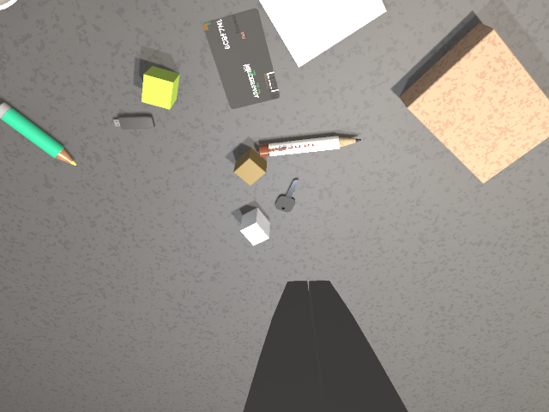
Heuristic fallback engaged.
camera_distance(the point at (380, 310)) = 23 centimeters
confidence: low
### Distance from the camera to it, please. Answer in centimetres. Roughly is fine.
Roughly 59 centimeters

